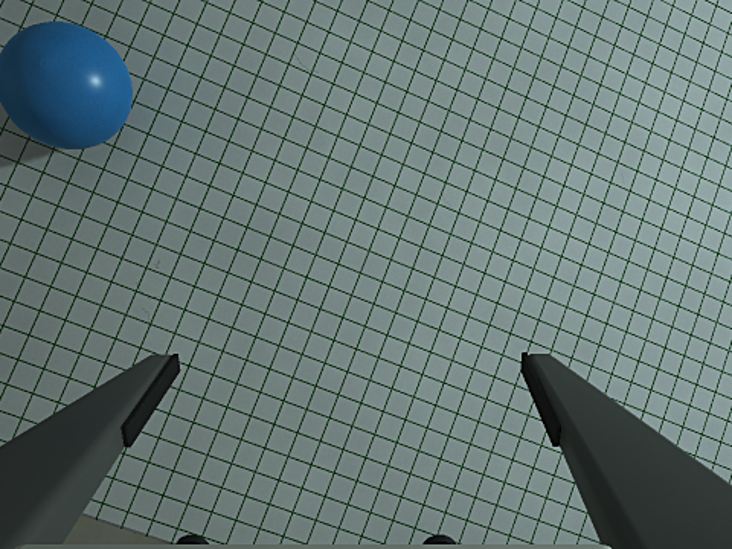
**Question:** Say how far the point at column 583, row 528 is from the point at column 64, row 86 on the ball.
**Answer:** About 29.2 cm

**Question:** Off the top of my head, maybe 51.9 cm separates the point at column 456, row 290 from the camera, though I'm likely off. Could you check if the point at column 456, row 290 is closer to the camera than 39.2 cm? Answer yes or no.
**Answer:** Yes

